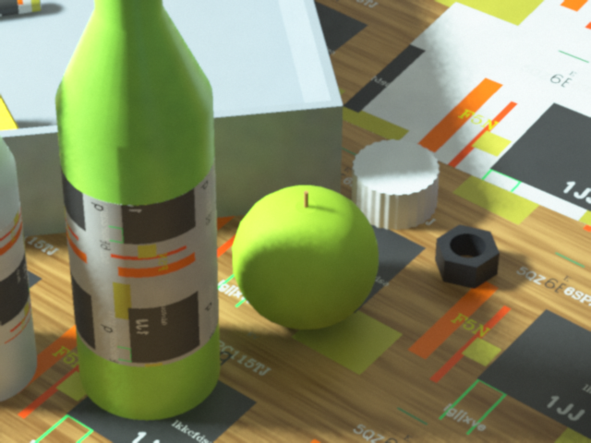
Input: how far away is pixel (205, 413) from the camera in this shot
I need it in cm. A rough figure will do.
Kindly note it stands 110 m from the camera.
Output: It looks closer to 108 centimeters, so I'd double-check that 110 m.
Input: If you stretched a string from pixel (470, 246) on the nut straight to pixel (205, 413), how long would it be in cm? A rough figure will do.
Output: 19 centimeters
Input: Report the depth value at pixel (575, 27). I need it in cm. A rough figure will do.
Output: 134 centimeters
